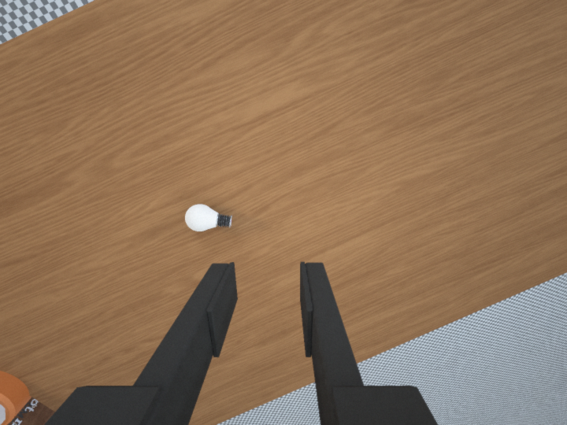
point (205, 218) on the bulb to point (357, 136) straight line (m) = 0.173
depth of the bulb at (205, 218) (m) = 0.196
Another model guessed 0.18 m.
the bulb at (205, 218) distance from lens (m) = 0.196
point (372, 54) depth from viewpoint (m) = 0.19
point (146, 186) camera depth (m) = 0.202
